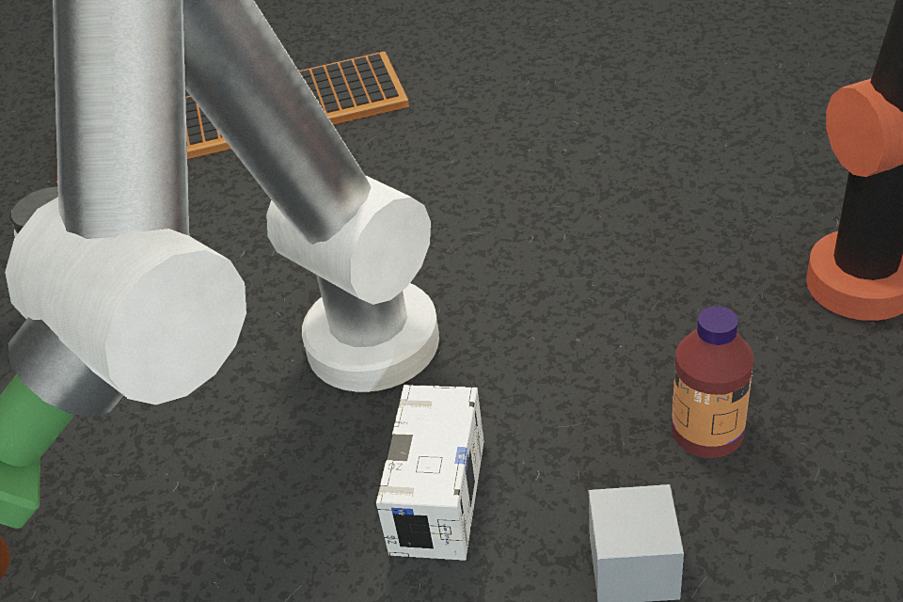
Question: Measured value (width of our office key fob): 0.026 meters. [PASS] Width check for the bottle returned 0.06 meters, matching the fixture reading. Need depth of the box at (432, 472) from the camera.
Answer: 0.84 meters

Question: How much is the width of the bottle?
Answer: 0.06 meters

